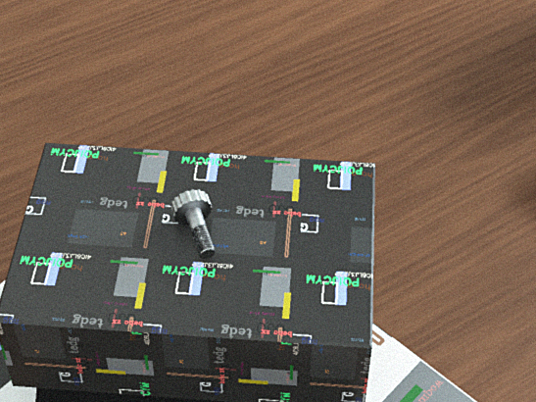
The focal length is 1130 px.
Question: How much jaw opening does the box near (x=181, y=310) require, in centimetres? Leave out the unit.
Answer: 9.2

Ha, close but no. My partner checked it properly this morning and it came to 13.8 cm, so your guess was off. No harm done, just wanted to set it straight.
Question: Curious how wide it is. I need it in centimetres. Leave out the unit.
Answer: 13.8

